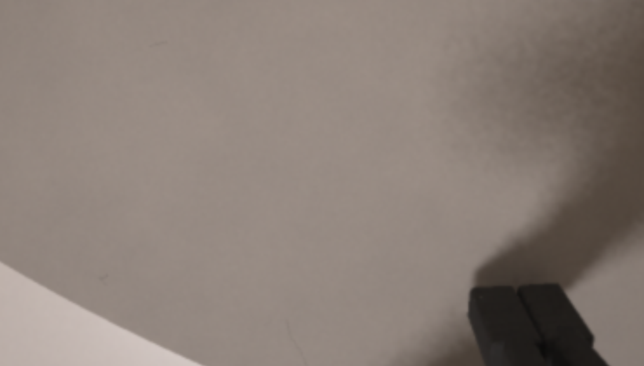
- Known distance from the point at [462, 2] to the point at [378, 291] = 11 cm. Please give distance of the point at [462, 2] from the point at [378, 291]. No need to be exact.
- 11 cm
